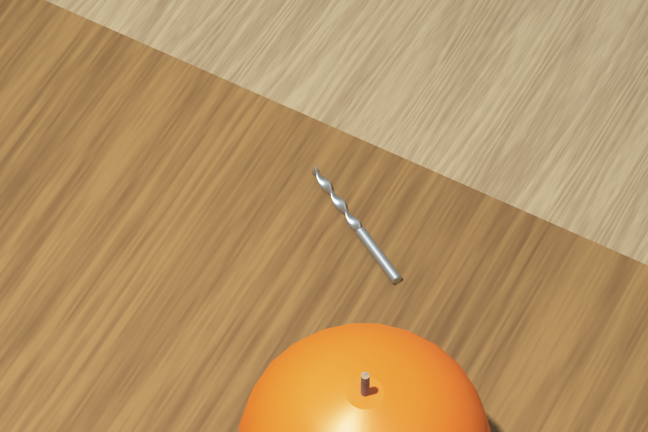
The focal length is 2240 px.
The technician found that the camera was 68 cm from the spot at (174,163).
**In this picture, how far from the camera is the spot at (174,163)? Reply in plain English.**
That's given as 68 cm.

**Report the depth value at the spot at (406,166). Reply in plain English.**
The camera is 68 cm from the spot at (406,166).

